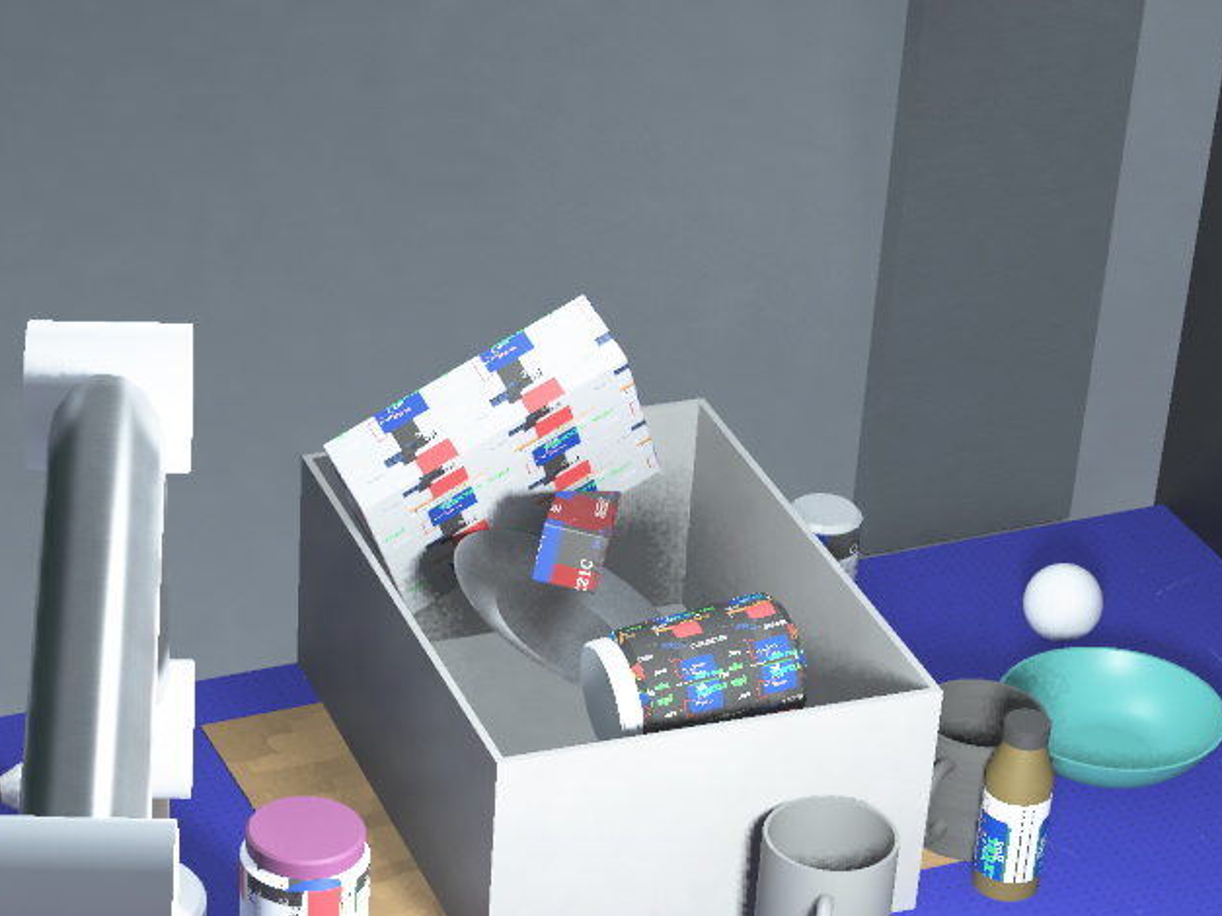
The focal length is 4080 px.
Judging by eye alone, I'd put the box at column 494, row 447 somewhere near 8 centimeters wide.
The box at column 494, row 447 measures 20 centimeters across.
